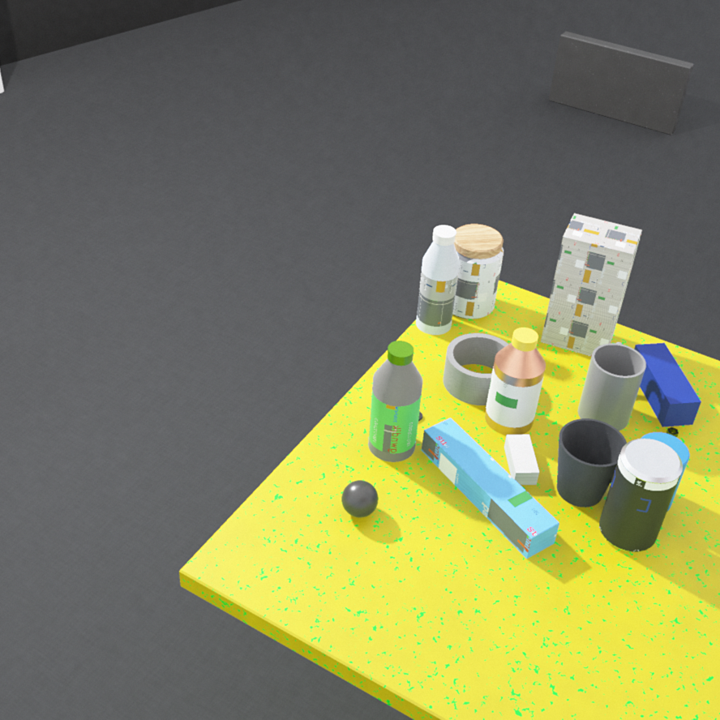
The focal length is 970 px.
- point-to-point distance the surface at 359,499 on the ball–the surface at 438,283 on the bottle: 36.9 cm
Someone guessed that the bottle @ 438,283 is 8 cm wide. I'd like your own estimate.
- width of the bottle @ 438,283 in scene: 5 cm
